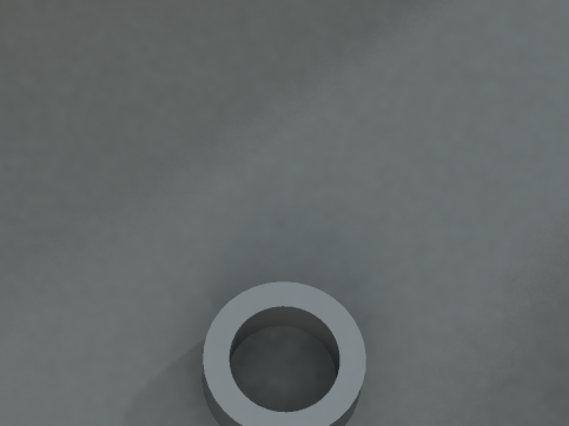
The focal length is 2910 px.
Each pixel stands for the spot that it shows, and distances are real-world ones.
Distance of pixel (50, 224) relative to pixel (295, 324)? 8 cm.
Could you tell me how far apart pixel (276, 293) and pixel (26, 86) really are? 11 cm.
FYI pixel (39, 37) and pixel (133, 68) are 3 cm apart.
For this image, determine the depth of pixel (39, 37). 87 cm.
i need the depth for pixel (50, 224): 85 cm.
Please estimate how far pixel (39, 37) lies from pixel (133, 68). 3 cm.
